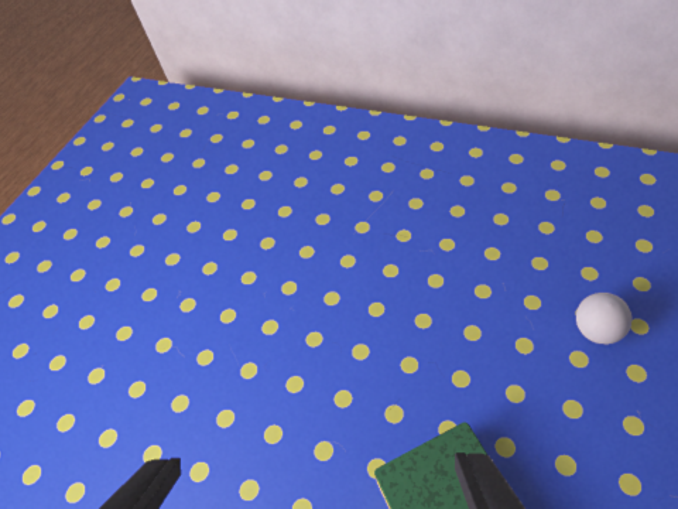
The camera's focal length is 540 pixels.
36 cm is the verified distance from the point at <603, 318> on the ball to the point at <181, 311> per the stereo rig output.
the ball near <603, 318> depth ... 39.6 cm
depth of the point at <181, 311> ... 50.1 cm
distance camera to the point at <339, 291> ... 48.9 cm
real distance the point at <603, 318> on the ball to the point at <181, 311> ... 36 cm
